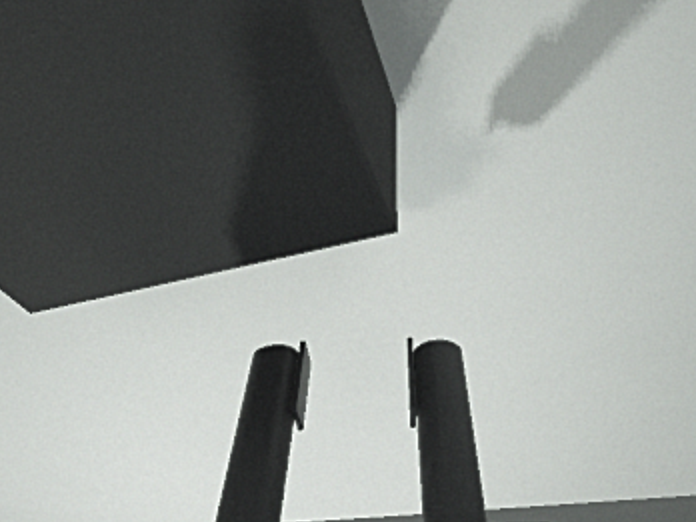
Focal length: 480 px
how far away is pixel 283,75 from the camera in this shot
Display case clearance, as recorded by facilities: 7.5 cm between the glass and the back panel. Approx. 6.9 cm
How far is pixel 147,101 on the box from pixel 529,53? Approx. 9.1 cm
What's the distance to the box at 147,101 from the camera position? Approx. 7.5 cm
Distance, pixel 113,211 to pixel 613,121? Approx. 12.6 cm
